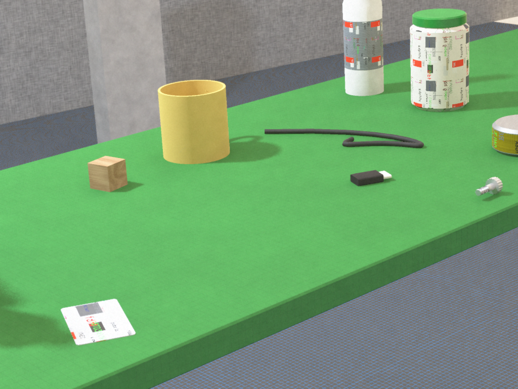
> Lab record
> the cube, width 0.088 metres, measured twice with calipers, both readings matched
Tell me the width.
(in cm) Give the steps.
Actual size ≈ 8.8 cm (your figure)
Answer: 8.8 cm
